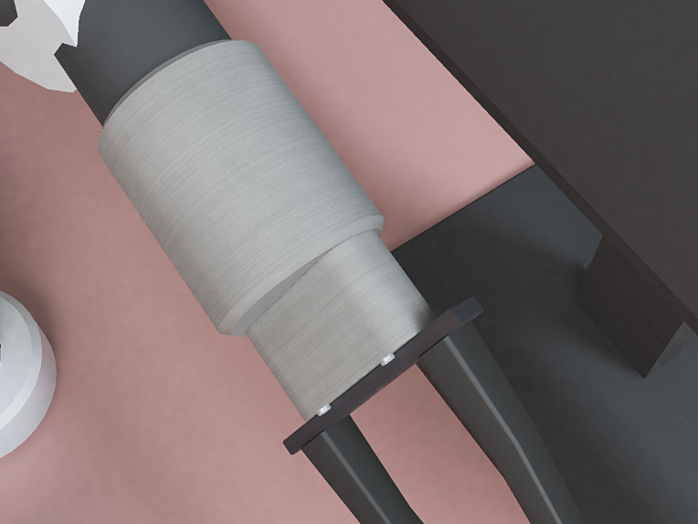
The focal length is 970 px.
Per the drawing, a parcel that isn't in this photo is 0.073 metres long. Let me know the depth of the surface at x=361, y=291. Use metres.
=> 0.291 metres
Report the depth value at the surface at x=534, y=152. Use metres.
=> 0.459 metres
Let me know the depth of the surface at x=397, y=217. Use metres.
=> 0.563 metres
